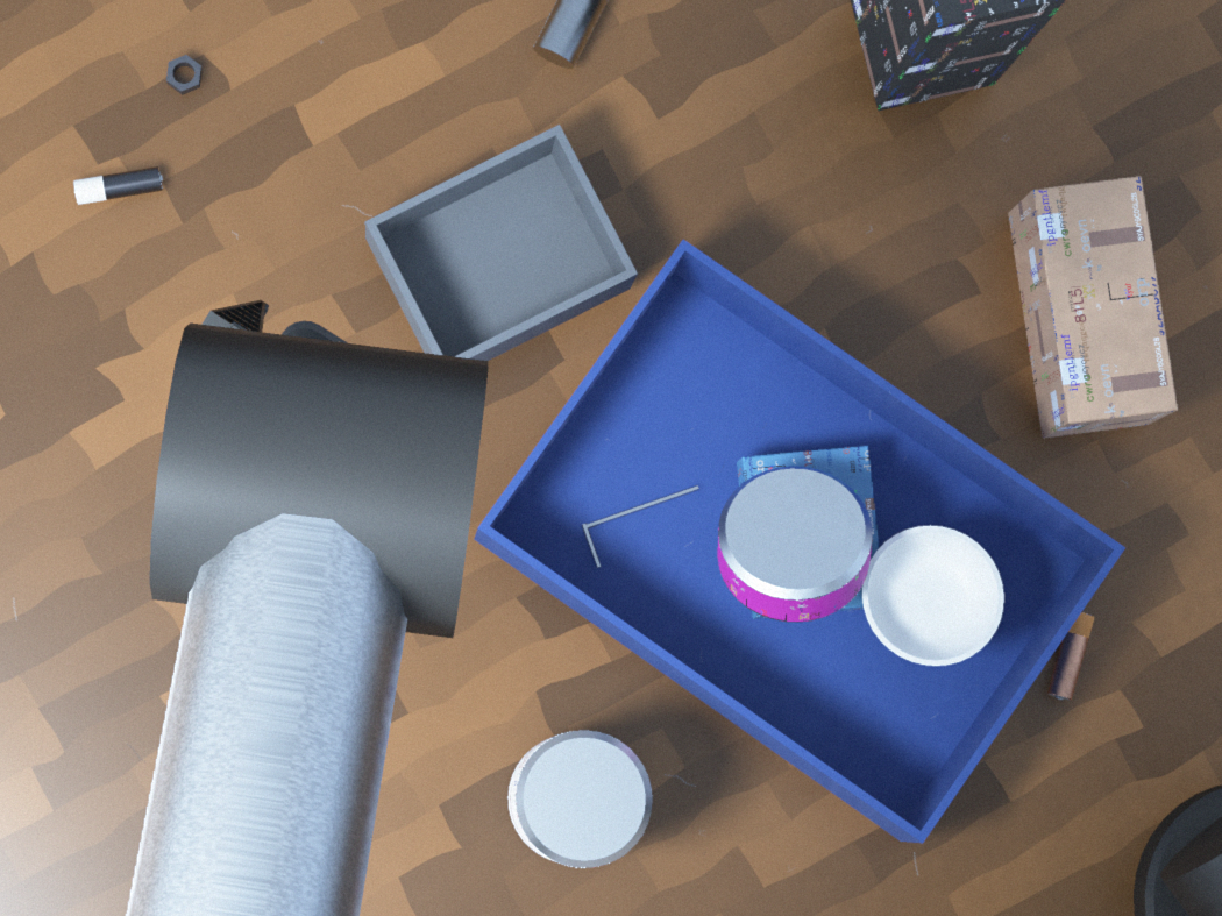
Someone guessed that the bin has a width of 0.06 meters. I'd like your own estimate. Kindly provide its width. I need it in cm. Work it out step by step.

Depth ≈ 176.6 cm
Edges: (399, 304), (600, 203)
Span in the image = √((600 - 399)² + (304 - 203)²) = 225 px
Focal length ≈ 3100 px
Real span = depth × span in the image / focal length = 176.6 × 225 / 3100 = 12.8 cm
